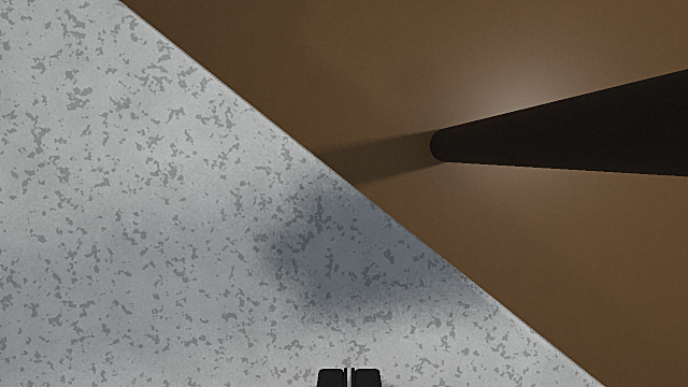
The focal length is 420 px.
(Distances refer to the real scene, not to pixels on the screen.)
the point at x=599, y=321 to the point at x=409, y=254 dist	124.7 centimetres
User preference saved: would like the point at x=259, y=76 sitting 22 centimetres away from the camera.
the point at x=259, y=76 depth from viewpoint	107.6 centimetres
